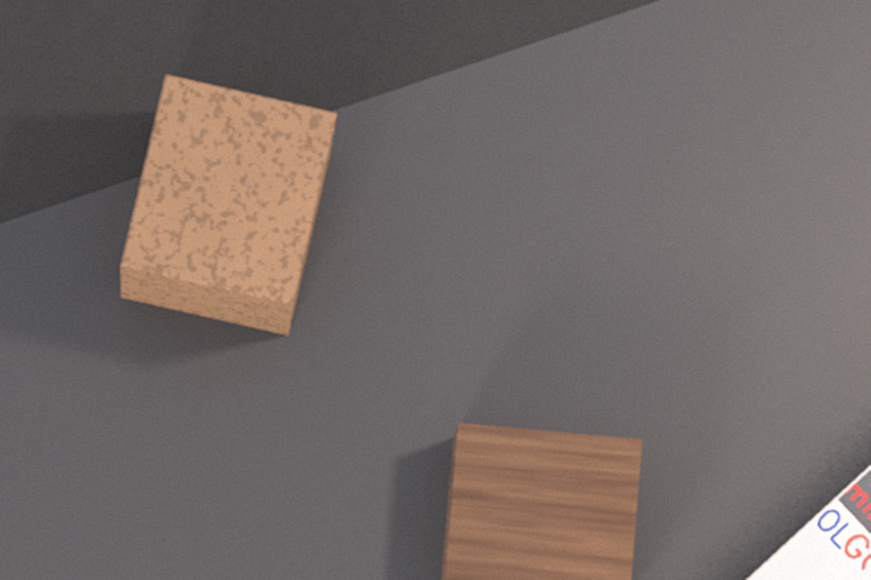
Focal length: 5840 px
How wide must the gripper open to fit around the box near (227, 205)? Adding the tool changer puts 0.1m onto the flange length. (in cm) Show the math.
Depth ≈ 195.1 cm
Edges: (140, 185), (313, 224)
Apparent size = √((313 - 140)² + (224 - 185)²) = 177 px
True size = depth · apparent size / focal length = 195.1 · 177 / 5840 = 5.9 cm
